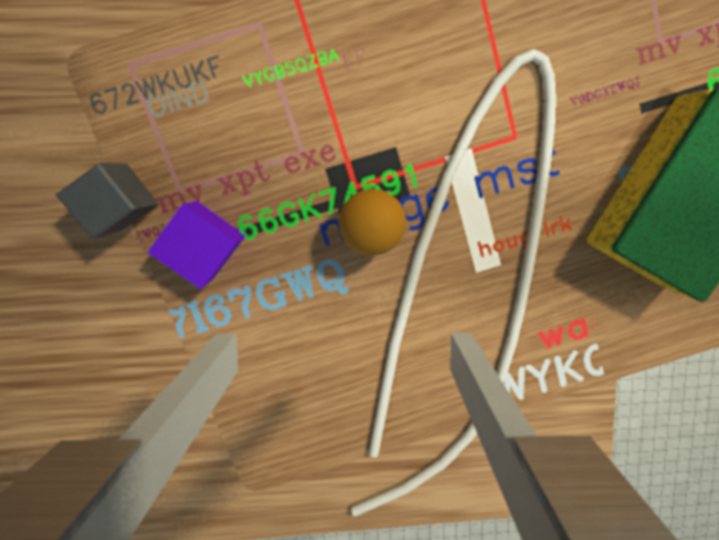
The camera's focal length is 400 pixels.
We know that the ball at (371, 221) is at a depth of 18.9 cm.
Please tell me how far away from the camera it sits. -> 18.9 cm
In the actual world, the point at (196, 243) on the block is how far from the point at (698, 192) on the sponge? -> Approximately 25.6 cm
